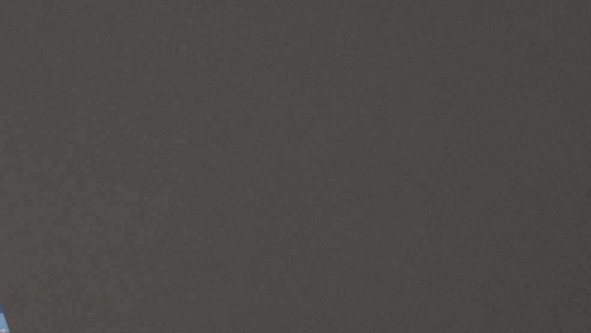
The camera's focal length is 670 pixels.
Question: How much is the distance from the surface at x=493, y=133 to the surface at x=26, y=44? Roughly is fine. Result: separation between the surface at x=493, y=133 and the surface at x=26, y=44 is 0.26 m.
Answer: It comes to 0.26 m.

